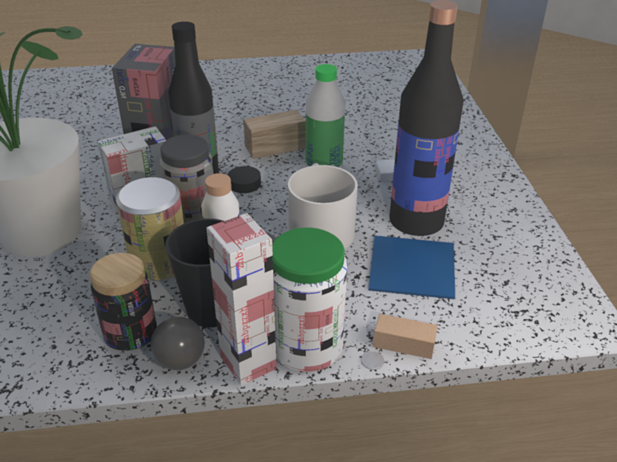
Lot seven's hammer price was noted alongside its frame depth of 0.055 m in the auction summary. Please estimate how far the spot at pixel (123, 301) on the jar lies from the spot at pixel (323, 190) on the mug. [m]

Estimated: 0.336 m.

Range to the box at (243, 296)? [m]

Its depth is about 0.665 m.

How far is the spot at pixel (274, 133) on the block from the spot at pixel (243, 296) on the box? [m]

Roughly 0.461 m in a straight line.

